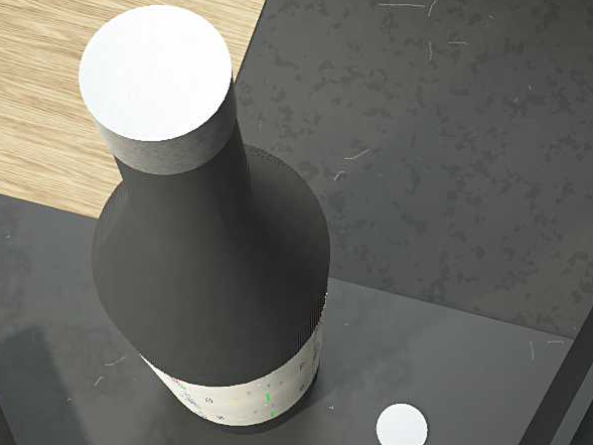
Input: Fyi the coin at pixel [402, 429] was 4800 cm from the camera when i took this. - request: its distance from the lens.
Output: Roughly 44.7 cm. The 4800 cm figure must have the wrong number or unit.
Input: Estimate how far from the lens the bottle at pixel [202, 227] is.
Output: About 22 cm.
